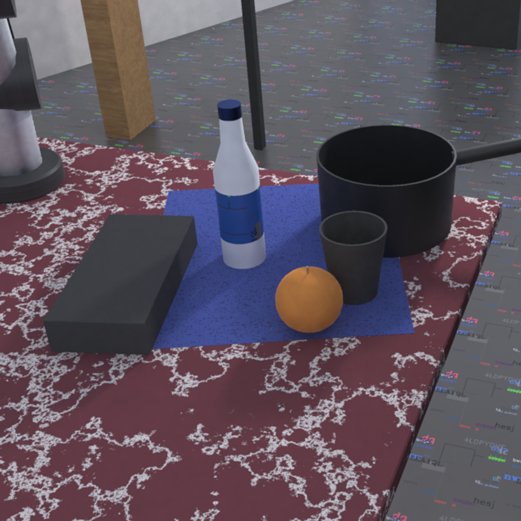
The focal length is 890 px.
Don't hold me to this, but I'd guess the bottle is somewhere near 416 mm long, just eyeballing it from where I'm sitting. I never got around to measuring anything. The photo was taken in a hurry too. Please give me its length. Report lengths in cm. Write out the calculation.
Distance ≈ 117.5 cm
Edge pixels: (229, 99), (244, 268)
Size in the image = √((244 − 229)² + (268 − 99)²) = 170 px
Actual size = distance × size in the image / focal length = 117.5 × 170 / 890 = 22.4 cm
